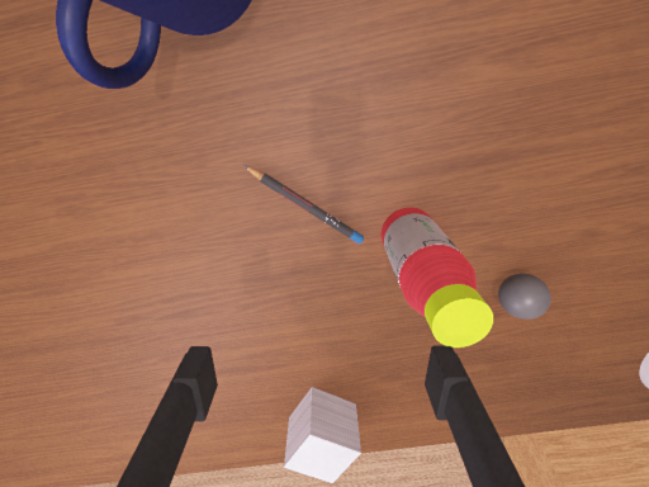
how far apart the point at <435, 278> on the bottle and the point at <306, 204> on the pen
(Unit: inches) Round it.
5
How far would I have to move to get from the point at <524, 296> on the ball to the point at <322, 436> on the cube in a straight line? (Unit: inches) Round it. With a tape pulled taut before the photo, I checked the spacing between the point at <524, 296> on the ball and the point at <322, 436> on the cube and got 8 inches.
8
